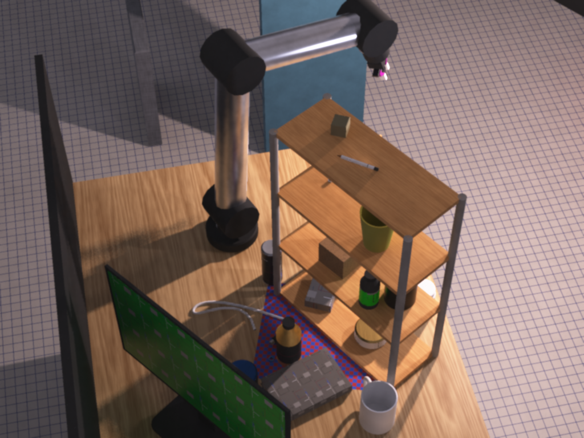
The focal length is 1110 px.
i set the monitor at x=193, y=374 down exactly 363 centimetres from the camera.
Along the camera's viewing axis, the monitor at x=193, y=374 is 363 centimetres out.
